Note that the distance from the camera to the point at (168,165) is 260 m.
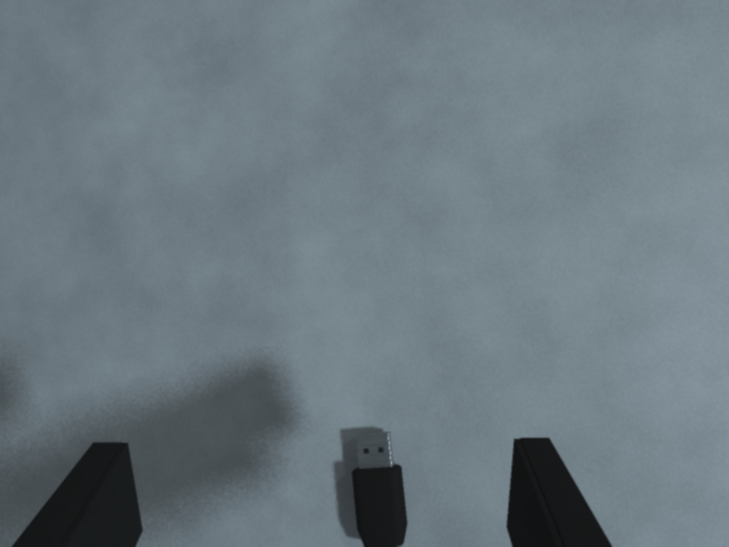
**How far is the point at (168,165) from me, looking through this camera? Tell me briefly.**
Roughly 259mm. The 260 m figure must have the wrong number or unit.

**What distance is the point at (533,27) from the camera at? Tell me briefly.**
Roughly 234mm.

